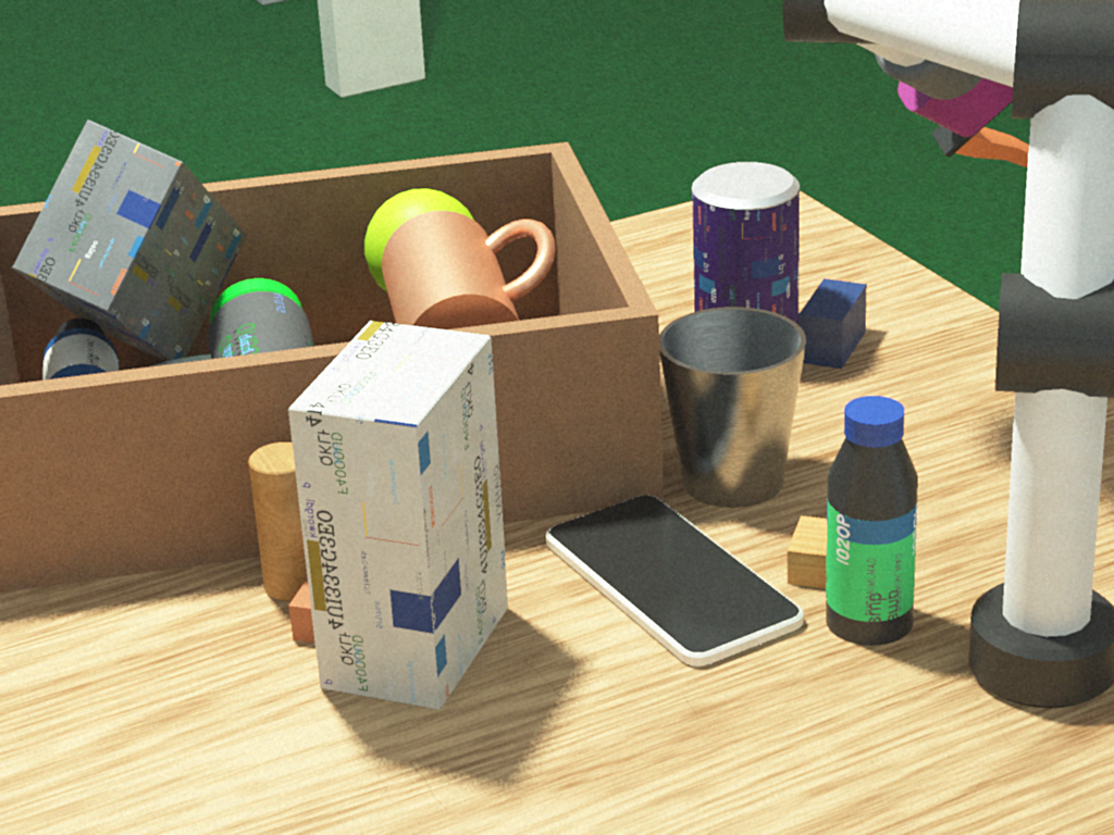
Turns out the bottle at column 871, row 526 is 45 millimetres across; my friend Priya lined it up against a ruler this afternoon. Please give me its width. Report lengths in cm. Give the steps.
Real span = 4.5 cm, as given
No estimate is needed, so the answer is 4.5 cm.
